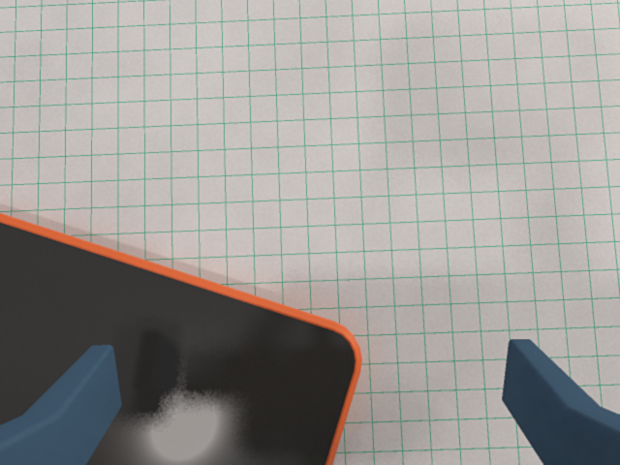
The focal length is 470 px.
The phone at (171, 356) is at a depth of 12.9 cm.
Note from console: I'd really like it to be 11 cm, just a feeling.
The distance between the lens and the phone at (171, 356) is 12.9 cm.
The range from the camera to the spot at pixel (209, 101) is 14.4 cm.
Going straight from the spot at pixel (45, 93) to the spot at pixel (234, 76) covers 5.9 cm.
